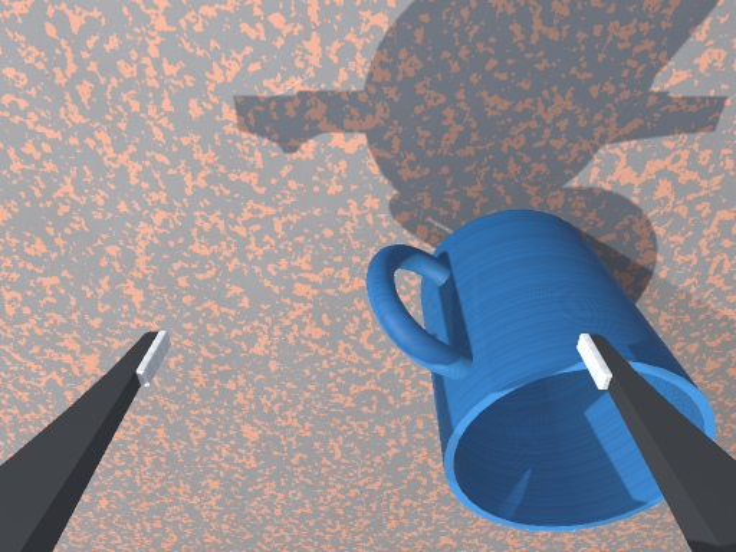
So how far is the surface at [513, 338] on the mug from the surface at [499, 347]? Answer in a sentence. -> I'd say 5 mm.
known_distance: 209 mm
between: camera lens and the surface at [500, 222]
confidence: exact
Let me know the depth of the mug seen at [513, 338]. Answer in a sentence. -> The camera is 152 mm from the mug seen at [513, 338].
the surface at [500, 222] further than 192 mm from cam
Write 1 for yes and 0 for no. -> 1
